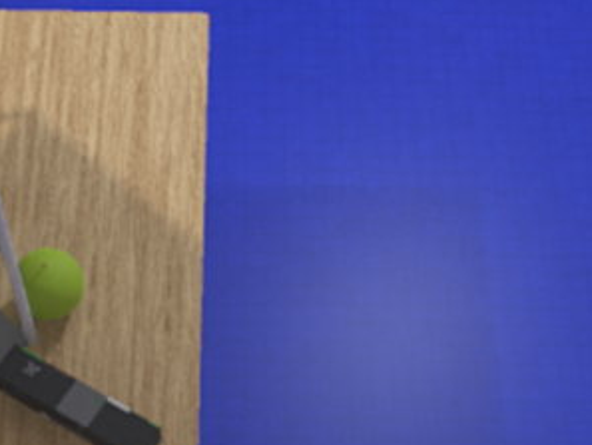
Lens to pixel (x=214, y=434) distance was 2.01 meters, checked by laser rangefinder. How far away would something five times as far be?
That would be 10.05 meters.

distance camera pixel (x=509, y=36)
2.52 meters from the camera.

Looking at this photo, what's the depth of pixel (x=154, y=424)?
1.31 meters.

